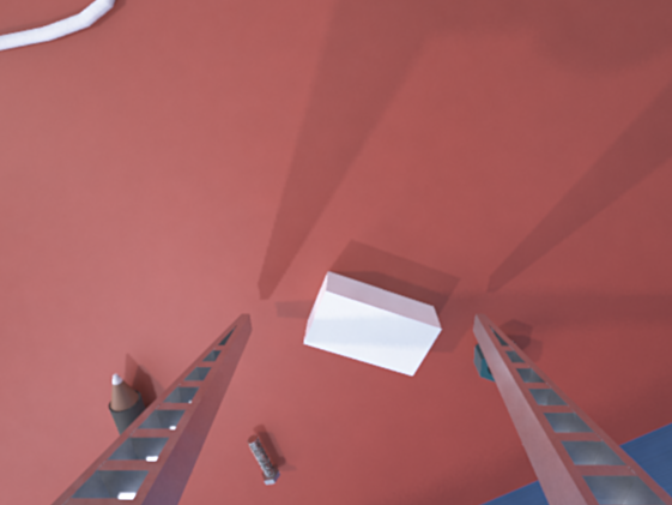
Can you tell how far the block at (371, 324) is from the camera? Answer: 0.147 m
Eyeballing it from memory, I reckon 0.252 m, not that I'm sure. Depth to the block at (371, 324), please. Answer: 0.147 m
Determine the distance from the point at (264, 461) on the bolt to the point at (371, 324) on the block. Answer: 0.12 m
